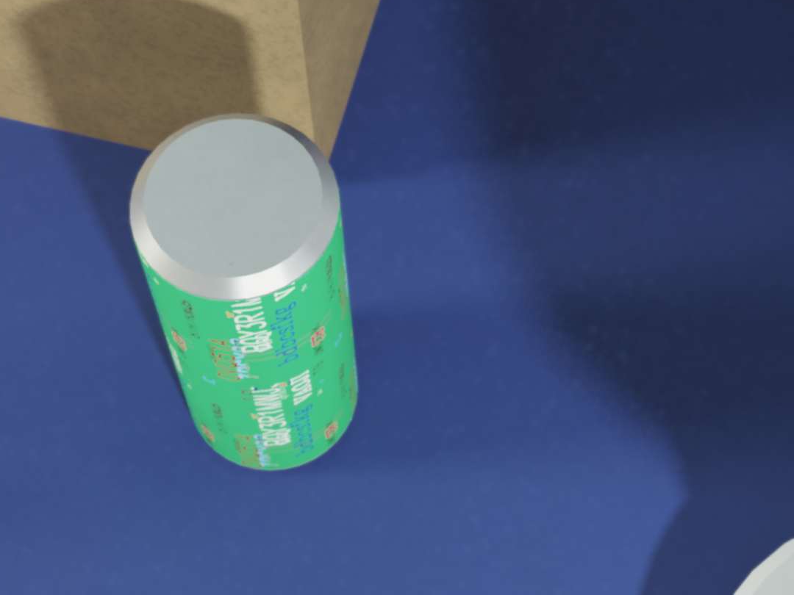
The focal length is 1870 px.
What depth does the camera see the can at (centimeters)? 45.8
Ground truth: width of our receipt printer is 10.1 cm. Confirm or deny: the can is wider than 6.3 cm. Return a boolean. false
